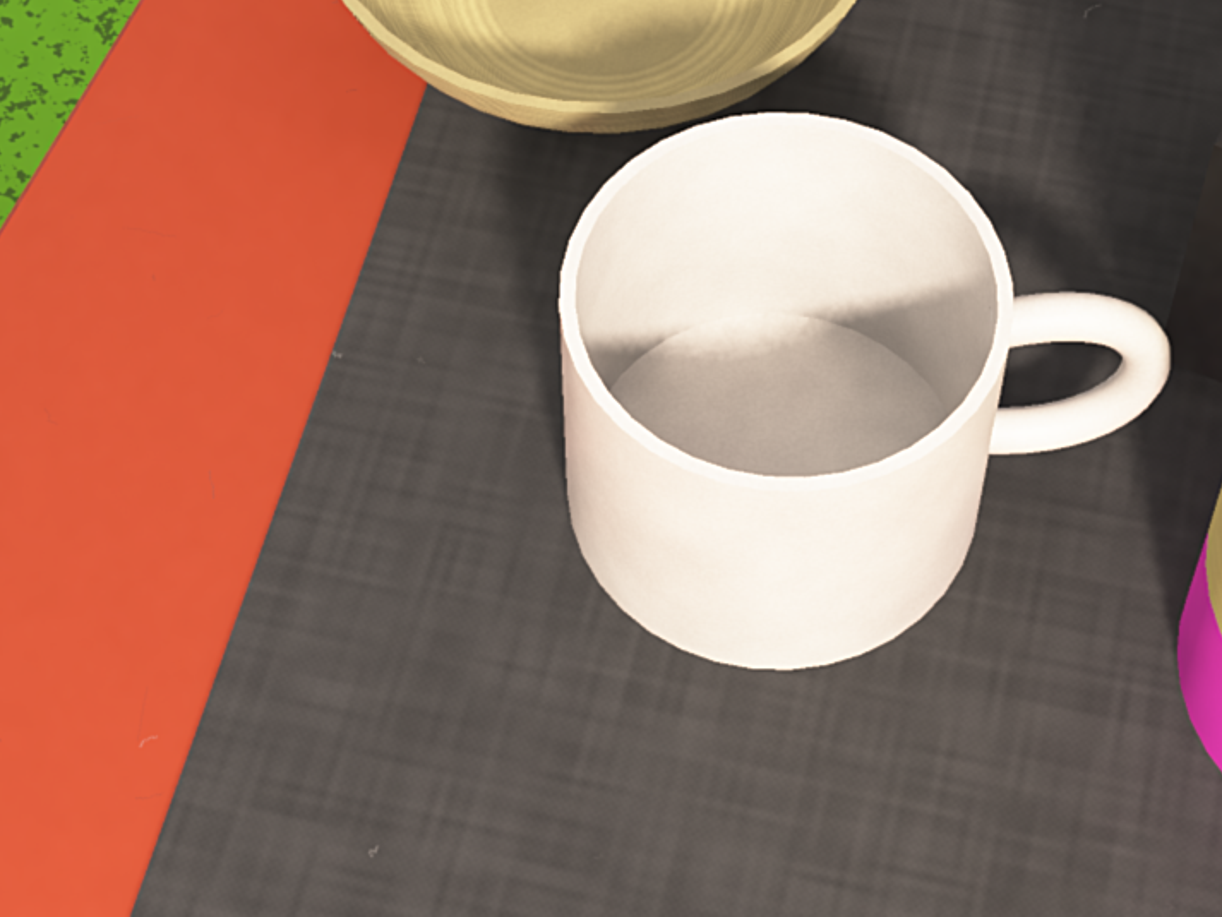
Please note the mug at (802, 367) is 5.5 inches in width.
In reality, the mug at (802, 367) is 5.5 inches wide.
